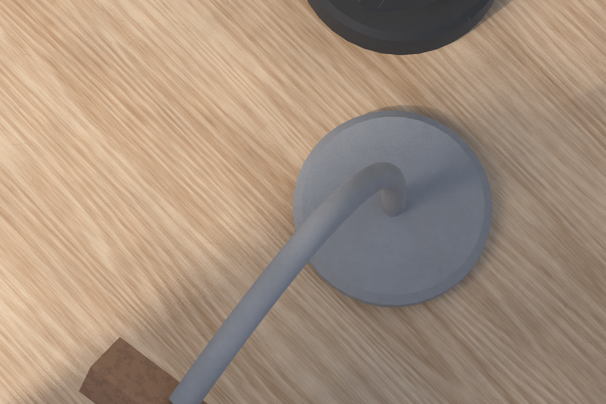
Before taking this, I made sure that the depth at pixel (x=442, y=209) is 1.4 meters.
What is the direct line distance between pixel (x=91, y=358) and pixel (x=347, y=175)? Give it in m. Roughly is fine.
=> 0.2
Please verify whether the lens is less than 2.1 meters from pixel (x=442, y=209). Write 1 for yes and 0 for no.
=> 1
